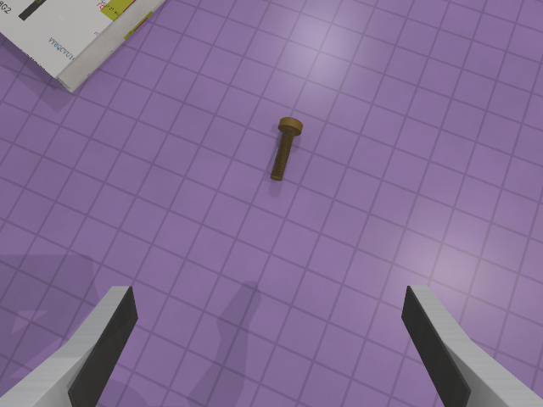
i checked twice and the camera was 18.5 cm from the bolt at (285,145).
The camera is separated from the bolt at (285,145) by 18.5 cm.
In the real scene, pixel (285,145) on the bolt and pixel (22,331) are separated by 16.3 cm, point to point.
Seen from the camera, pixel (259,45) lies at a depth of 20.7 cm.
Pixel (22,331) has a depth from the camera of 17.9 cm.
